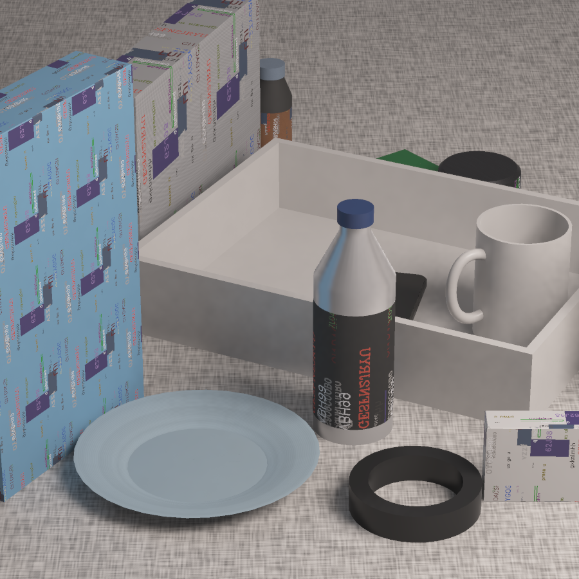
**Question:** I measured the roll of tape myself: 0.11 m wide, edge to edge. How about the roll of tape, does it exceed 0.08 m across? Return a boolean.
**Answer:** True

